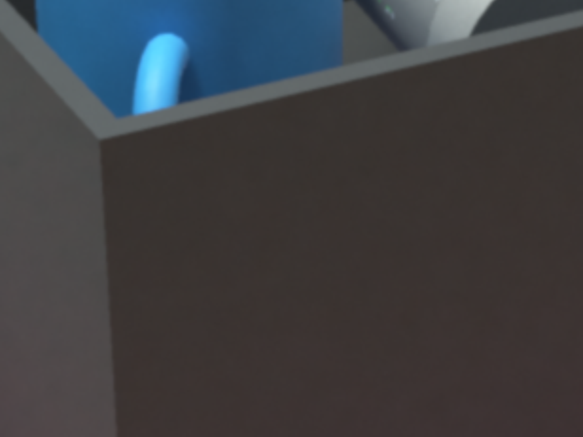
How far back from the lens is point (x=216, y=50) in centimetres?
approx. 62.5 centimeters
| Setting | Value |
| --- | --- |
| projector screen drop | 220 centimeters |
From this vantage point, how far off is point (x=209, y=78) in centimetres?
approx. 62.9 centimeters
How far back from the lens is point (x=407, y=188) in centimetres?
approx. 55.4 centimeters
